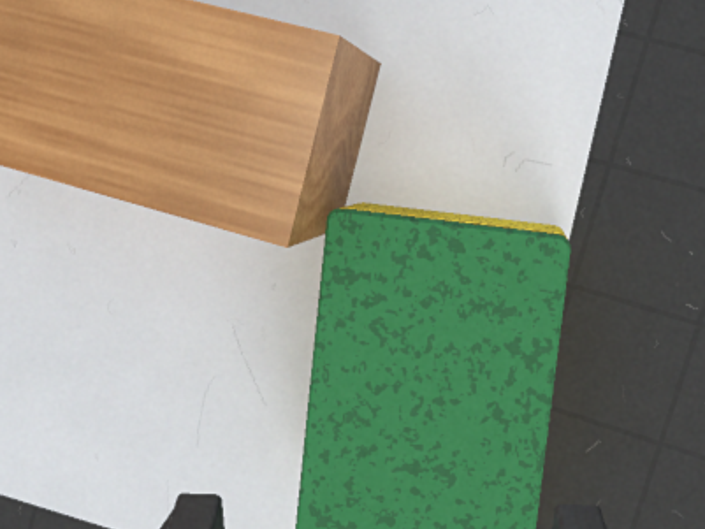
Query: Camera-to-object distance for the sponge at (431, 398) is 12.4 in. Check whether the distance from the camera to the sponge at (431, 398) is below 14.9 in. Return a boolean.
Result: True
